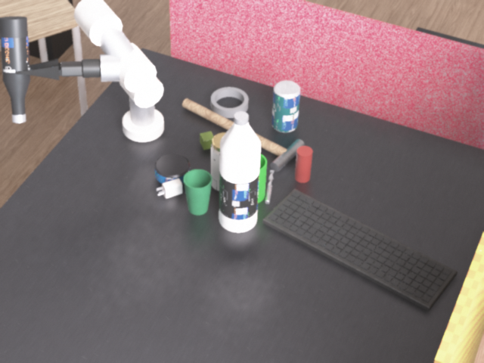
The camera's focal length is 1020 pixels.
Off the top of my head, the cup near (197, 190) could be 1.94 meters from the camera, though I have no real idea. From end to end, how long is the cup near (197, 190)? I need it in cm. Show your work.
Depth: about 234.8 cm
Opposite edges: (198, 169), (198, 214)
Size in pixels = 214 - 169 = 45 px
True size = depth * size in pixels / focal length = 234.8 * 45 / 1020 = 10.4 cm
